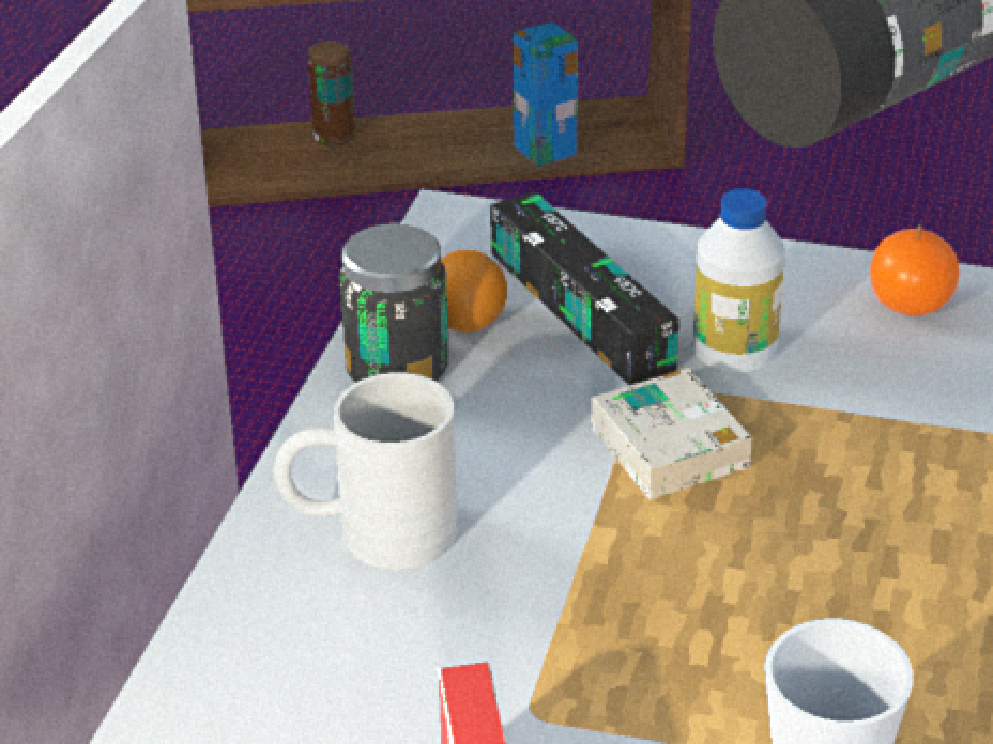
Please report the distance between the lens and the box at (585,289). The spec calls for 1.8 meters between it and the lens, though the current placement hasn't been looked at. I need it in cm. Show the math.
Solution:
Actual size: about 5.5 cm
Endpoints: (557, 316), (609, 259)
Size in pixels = sqrt((609 - 557)^2 + (316 - 259)^2) = 77 px
Focal length: about 2010 px
Distance = focal length * actual size / size in pixels = 2010 * 5.5 / 77 = 143.6 cm
